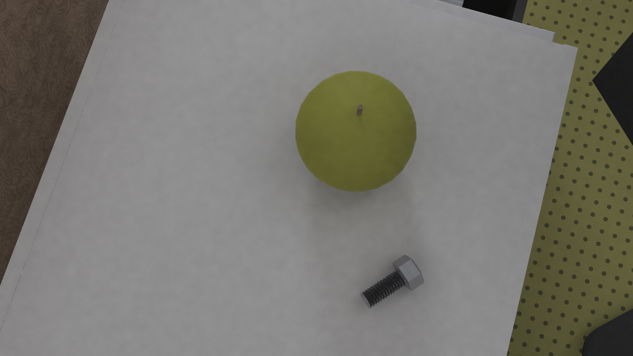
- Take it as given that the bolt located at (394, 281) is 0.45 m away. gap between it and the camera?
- 0.45 m
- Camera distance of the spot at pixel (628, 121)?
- 0.62 m
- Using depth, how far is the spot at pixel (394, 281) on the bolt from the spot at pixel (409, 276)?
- 0.008 m
